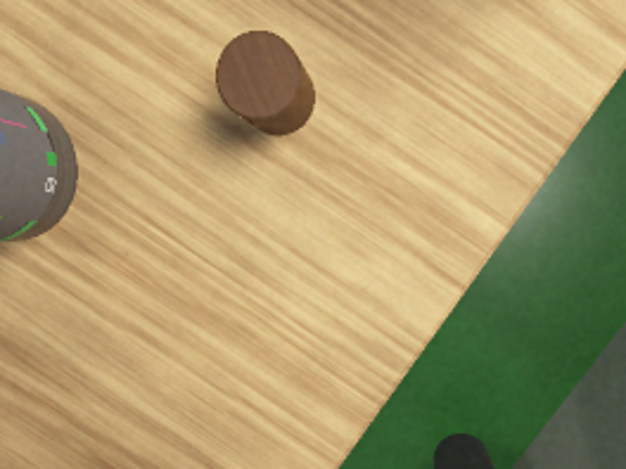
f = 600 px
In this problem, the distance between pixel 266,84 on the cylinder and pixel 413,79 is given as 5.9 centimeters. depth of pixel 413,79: 22.6 centimeters
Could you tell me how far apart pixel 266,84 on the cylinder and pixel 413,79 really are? 5.9 centimeters
